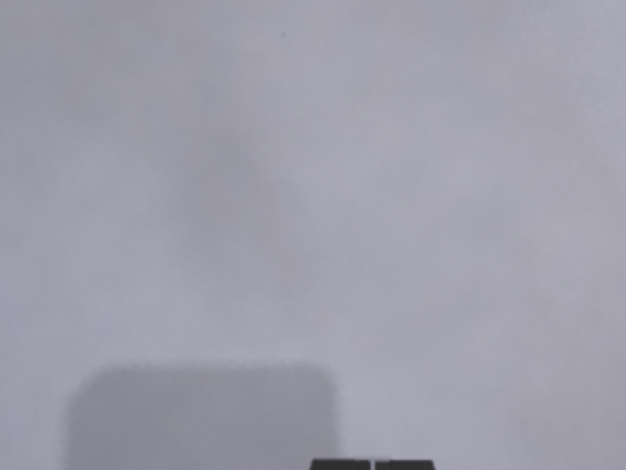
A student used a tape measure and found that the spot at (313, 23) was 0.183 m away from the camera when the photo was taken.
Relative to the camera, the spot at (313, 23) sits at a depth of 0.183 m.
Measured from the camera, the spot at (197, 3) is 0.19 m away.
